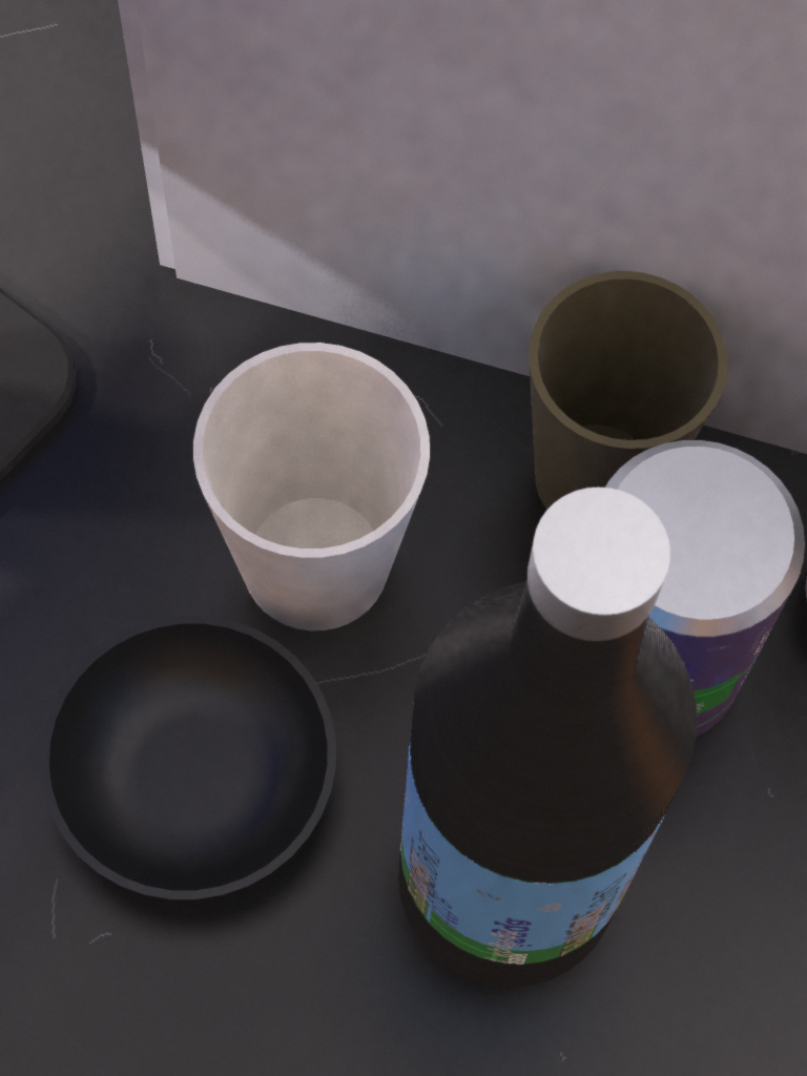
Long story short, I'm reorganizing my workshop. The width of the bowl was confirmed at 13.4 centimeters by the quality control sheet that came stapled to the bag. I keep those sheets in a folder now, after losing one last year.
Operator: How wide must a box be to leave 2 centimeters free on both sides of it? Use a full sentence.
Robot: It works out to 17.4 centimeters.
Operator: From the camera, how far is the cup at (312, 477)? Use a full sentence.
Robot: The camera sees the cup at (312, 477) at a depth of 106.2 centimeters.
